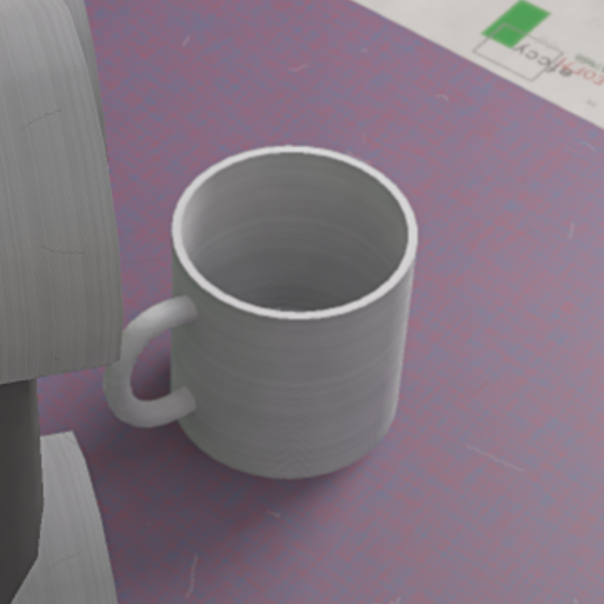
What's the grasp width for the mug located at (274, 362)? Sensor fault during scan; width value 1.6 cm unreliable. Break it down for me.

Depth ≈ 85.6 cm
Edges: (171, 261), (400, 358)
Size in pixels = √((400 − 171)² + (358 − 261)²) = 249 px
Focal length ≈ 2300 px
Actual size = depth × size in pixels ÷ focal length = 85.6 × 249 ÷ 2300 = 9.3 cm
